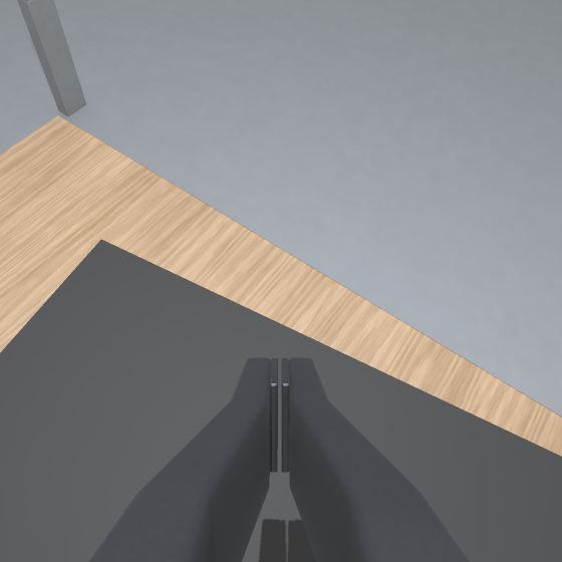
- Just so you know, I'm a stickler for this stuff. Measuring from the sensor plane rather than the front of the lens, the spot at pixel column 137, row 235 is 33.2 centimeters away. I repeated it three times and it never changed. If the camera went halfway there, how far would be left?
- 16.6 centimeters.
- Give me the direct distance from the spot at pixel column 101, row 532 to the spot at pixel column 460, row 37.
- 227.1 centimeters.
